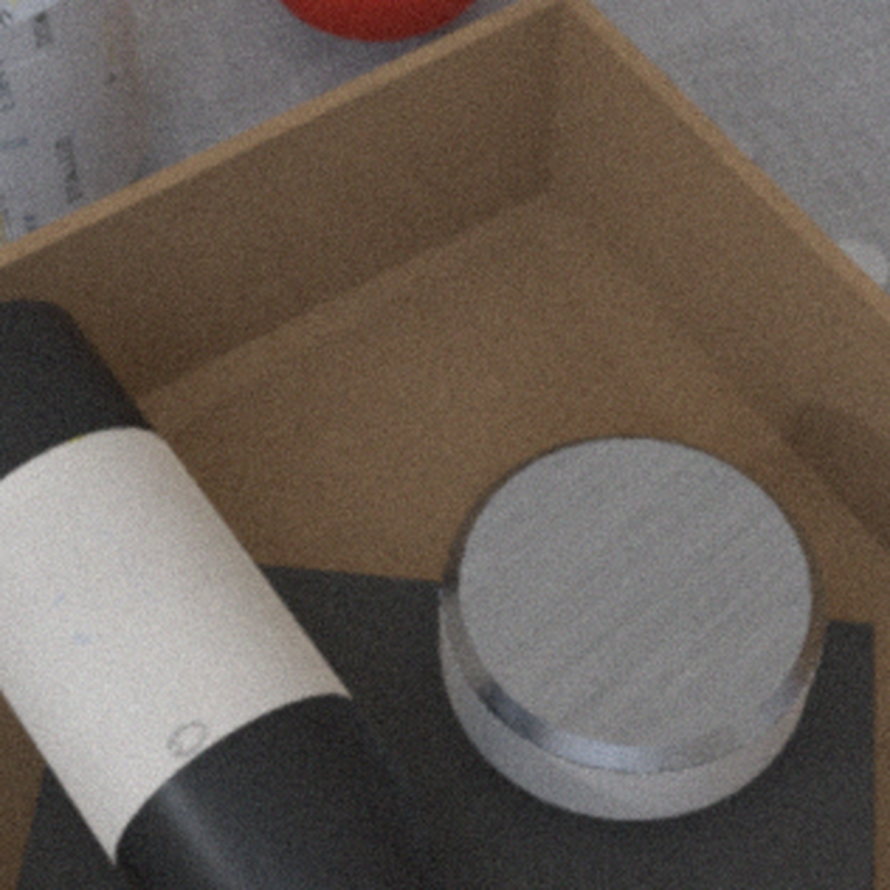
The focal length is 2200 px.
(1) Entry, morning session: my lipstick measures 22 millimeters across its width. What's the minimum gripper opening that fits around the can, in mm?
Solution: 83
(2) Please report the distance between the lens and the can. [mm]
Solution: 478
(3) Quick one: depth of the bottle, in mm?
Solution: 434
